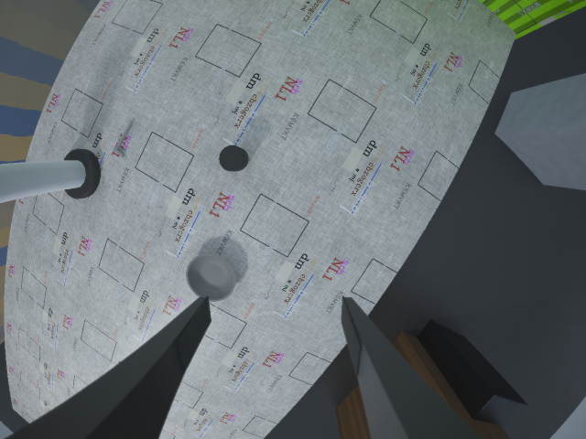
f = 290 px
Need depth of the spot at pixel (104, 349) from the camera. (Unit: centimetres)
Approx. 49.9 centimetres.
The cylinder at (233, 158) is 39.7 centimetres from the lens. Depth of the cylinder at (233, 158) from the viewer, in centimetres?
39.7 centimetres.
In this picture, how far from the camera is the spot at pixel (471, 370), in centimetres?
Approx. 99.5 centimetres.
